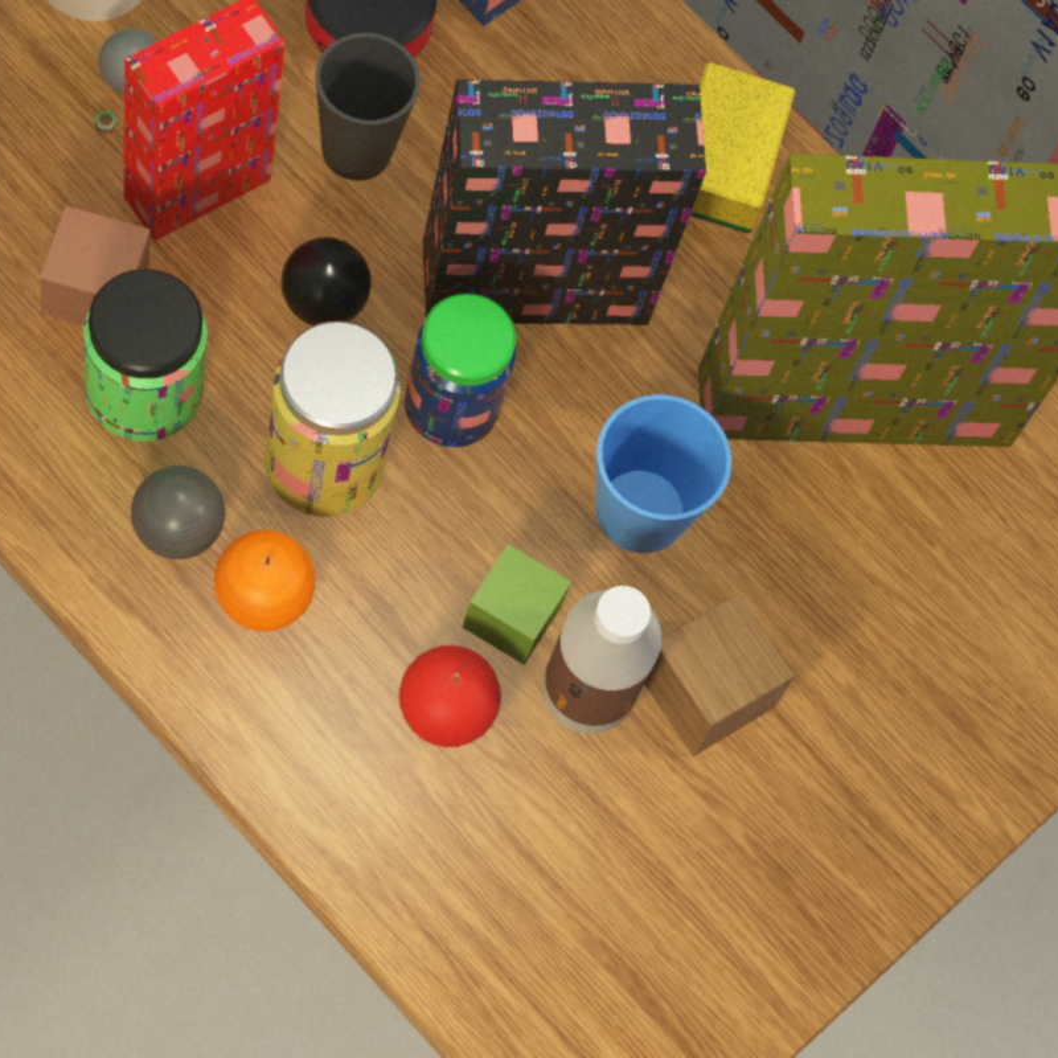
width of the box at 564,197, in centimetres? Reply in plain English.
16 centimetres or so.
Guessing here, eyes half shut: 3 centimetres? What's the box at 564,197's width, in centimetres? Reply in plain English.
Somewhere near 16 centimetres.
